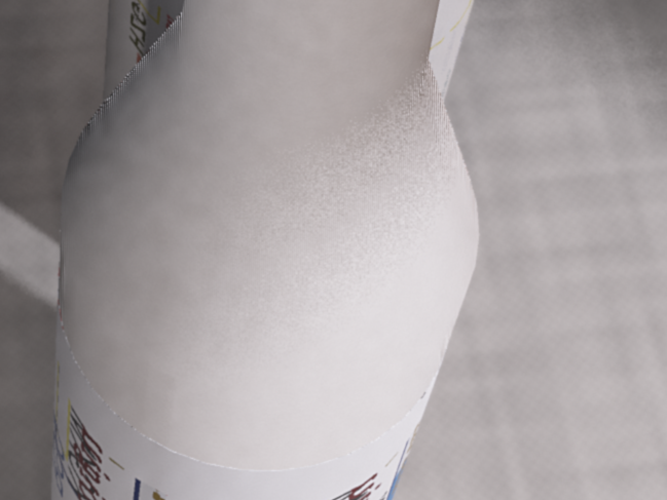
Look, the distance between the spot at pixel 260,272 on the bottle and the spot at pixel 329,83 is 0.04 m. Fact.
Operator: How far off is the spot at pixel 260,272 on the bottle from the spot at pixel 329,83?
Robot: 0.04 m.
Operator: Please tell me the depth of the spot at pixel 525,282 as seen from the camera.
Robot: Around 0.551 m.
